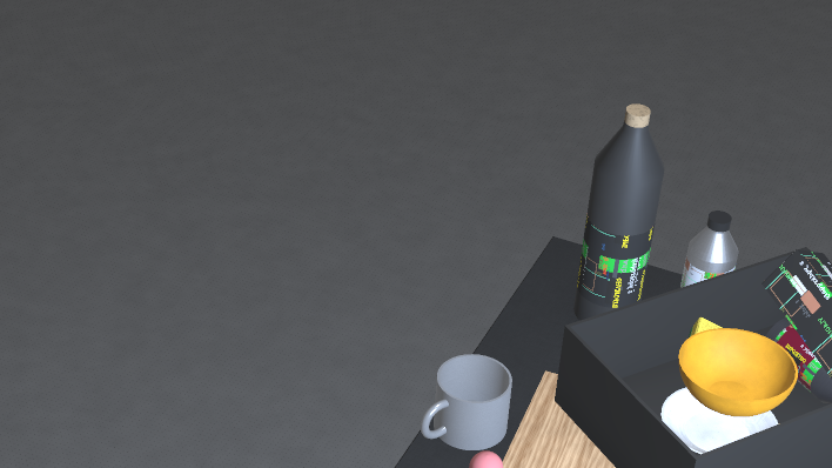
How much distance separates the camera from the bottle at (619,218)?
approx. 1.89 meters
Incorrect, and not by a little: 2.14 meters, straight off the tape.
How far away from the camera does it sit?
2.14 meters
